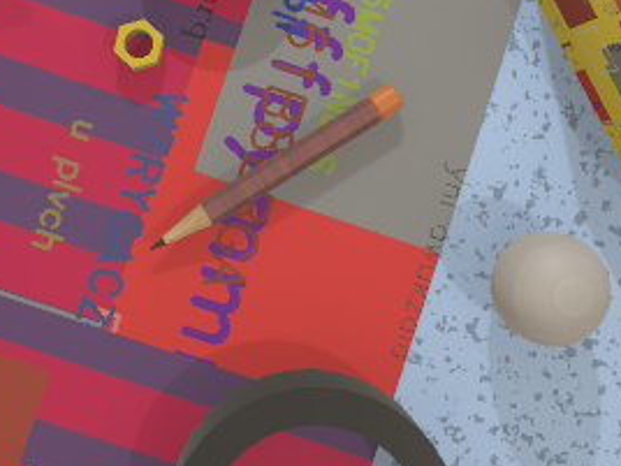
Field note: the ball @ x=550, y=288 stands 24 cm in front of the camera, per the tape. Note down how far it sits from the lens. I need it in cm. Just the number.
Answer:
24
